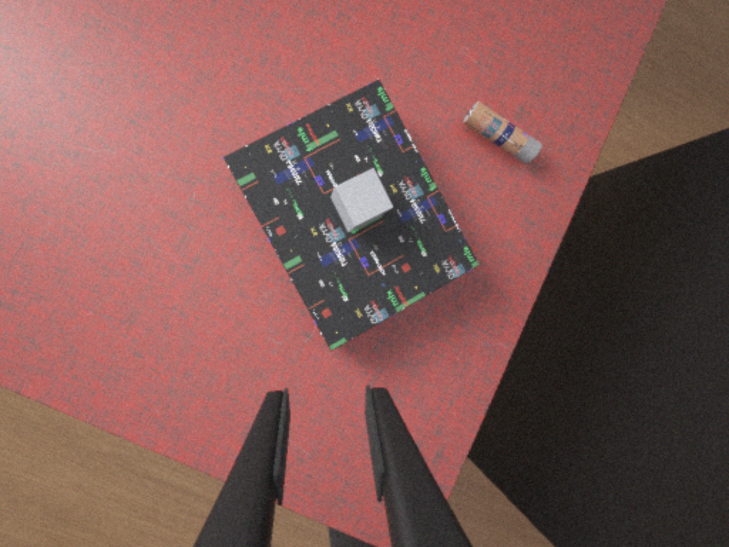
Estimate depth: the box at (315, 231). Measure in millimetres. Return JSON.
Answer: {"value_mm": 273}
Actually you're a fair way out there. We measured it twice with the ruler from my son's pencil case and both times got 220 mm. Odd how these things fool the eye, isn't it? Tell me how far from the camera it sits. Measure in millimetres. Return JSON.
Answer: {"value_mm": 220}
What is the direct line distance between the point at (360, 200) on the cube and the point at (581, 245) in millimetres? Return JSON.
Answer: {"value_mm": 604}
